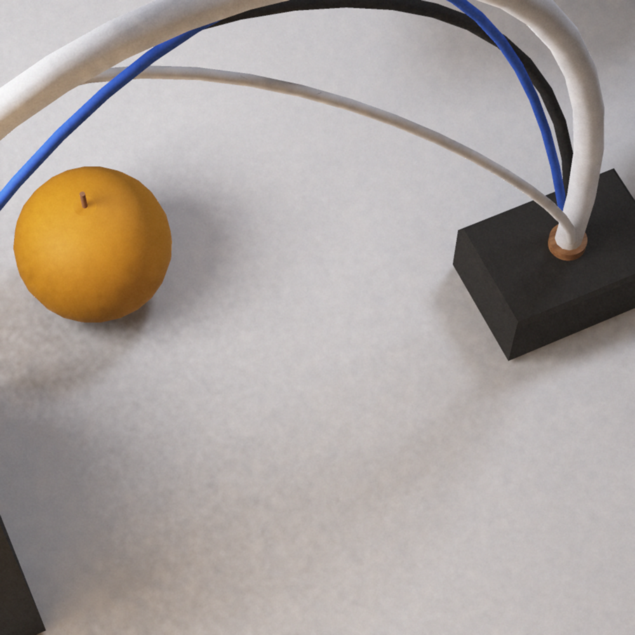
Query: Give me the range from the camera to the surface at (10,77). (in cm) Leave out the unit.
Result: 87.1
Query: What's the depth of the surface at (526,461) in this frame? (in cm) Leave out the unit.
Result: 76.9
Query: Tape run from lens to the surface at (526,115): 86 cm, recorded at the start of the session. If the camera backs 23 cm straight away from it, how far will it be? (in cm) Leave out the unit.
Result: 109
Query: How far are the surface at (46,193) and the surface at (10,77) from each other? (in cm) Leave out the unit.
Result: 13.3
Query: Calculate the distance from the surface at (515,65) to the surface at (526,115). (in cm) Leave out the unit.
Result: 20.2
